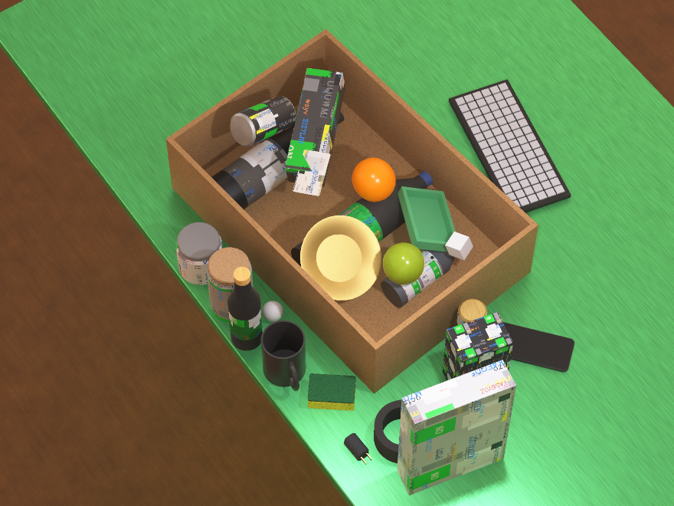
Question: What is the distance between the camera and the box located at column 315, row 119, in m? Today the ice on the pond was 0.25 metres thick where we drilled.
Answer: 3.78 metres.

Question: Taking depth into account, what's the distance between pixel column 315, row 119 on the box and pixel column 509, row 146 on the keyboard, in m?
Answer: 0.41 metres.

